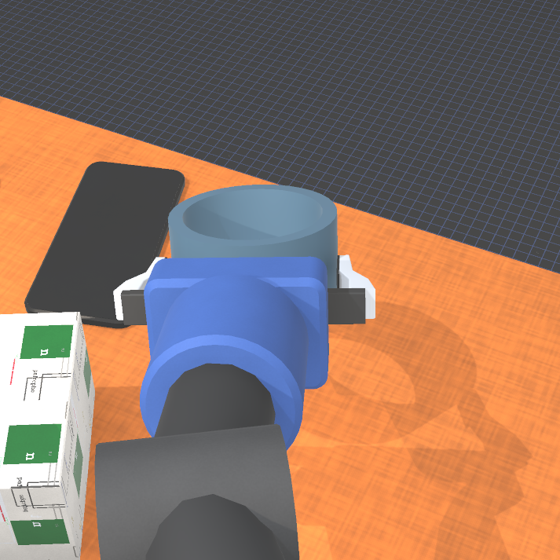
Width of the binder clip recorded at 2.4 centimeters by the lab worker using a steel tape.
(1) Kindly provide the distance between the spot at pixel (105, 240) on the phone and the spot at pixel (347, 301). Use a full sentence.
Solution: Taking depth into account, the spot at pixel (105, 240) on the phone and the spot at pixel (347, 301) are 27.5 centimeters apart.
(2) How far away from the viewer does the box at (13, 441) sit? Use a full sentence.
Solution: The box at (13, 441) has a depth from the camera of 53.4 centimeters.
